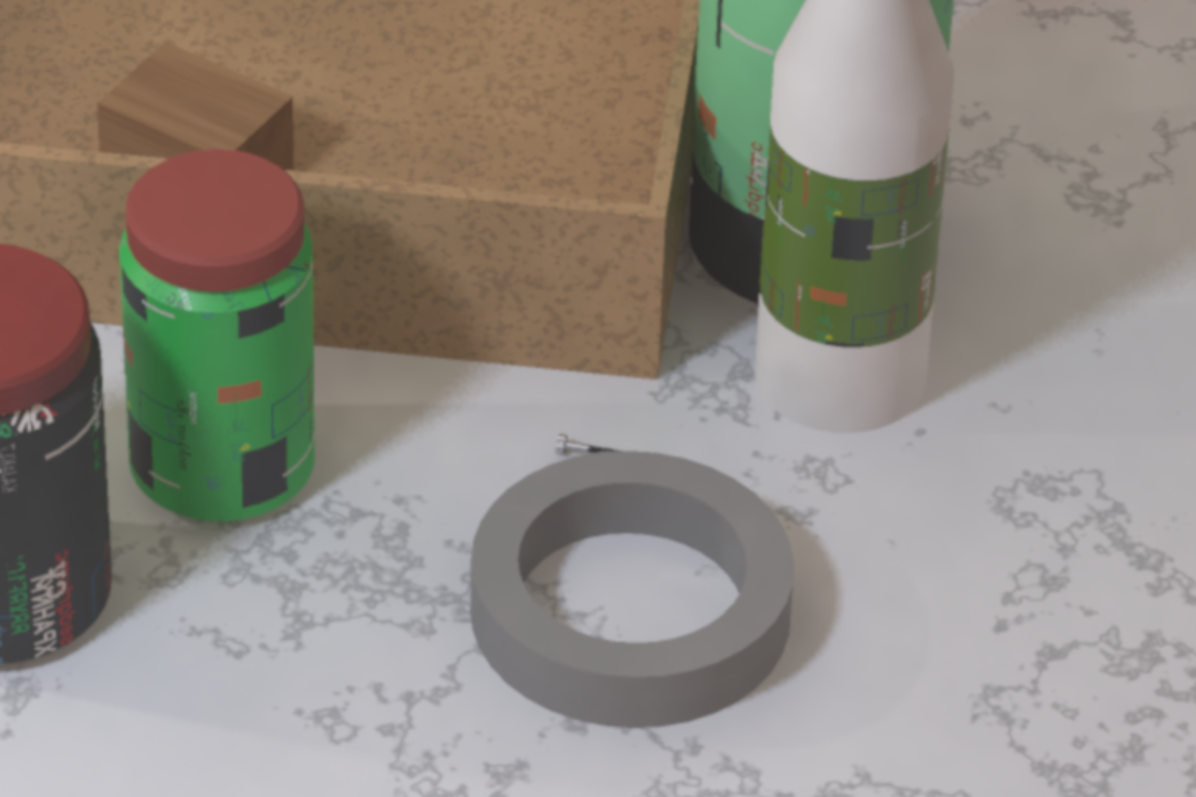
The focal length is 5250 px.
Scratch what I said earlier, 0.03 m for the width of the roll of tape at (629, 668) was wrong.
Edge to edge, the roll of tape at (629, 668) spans 0.11 m.
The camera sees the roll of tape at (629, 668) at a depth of 1.71 m.
